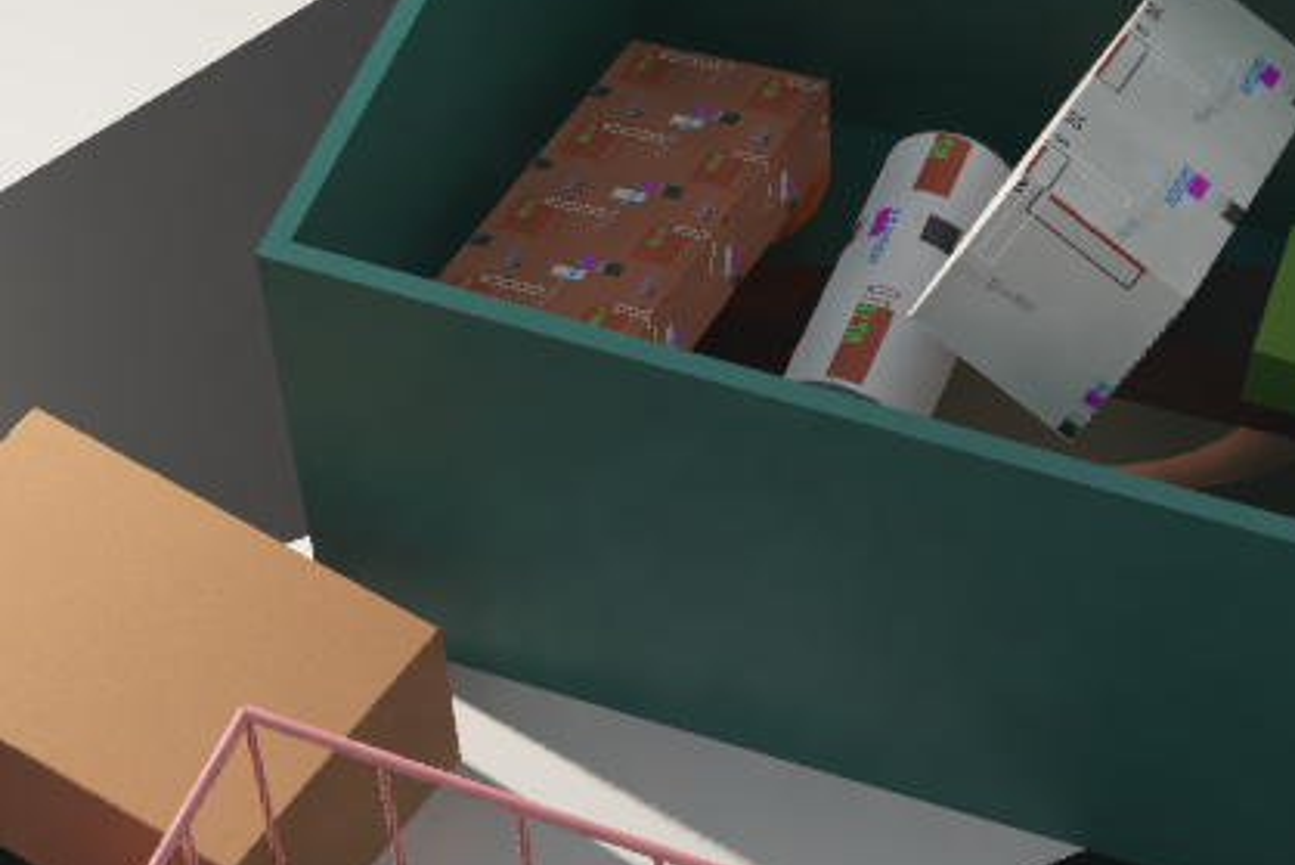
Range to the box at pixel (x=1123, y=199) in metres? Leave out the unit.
1.7
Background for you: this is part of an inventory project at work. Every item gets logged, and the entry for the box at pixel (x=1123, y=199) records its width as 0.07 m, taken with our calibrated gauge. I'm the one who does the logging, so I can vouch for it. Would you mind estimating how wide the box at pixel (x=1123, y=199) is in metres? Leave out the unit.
0.07
